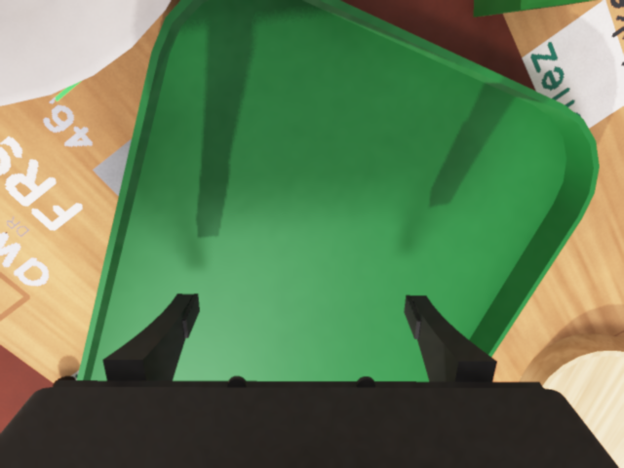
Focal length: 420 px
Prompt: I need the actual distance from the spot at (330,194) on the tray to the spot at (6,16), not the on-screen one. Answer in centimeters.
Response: 12.4 centimeters

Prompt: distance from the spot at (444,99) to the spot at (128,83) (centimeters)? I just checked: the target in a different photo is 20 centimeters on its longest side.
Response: 11.9 centimeters

